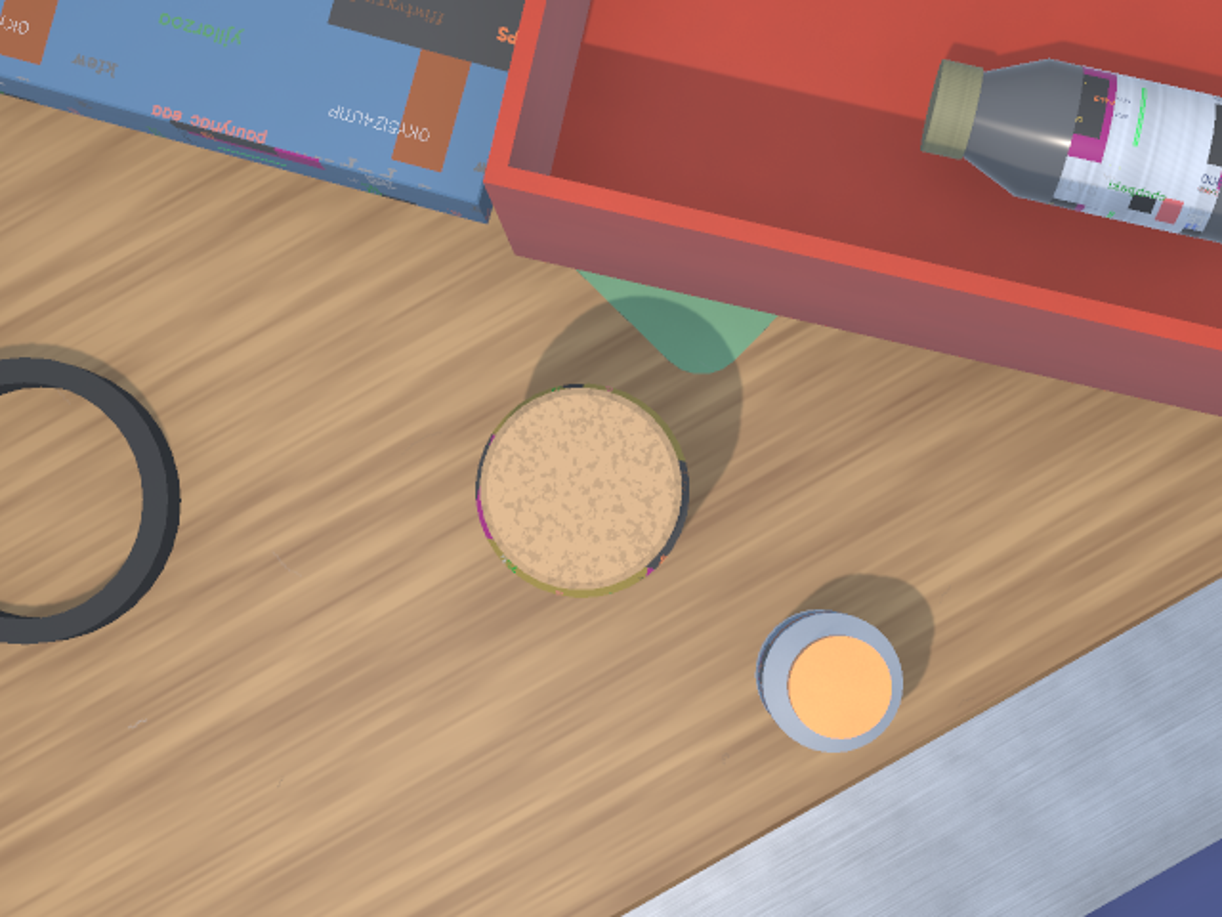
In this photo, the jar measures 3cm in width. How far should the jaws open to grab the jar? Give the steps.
Actual span ≈ 3.0 cm, as given
There's nothing to calculate: the width is 3.0 cm.
